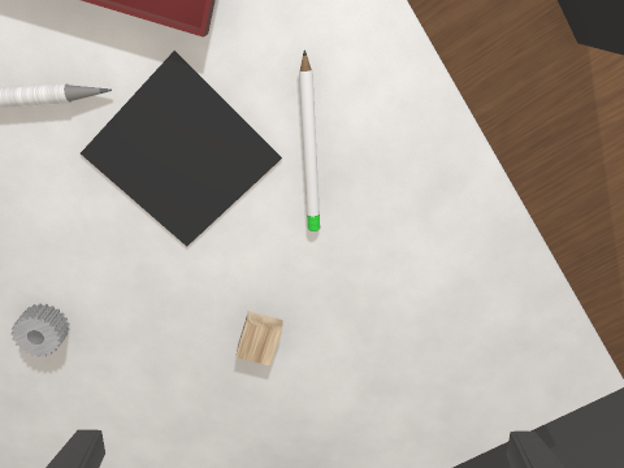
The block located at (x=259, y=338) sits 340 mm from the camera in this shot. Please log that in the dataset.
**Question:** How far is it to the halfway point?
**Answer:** 170 mm.

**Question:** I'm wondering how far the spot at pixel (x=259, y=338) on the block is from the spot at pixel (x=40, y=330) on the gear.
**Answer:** 129 mm.

